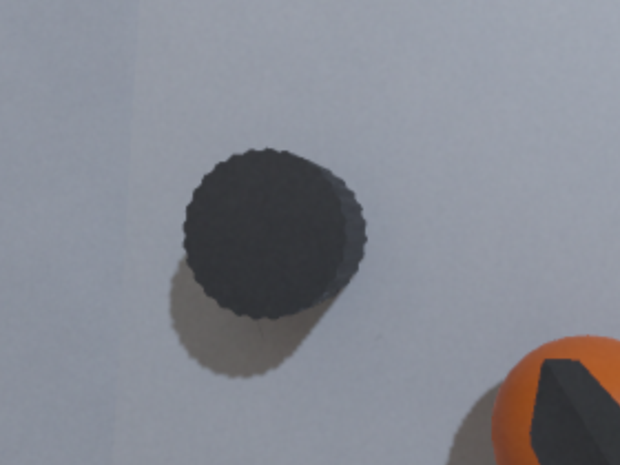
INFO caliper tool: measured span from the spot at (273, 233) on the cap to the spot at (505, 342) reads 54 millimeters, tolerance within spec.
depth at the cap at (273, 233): 137 millimeters
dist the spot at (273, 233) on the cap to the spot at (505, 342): 54 millimeters
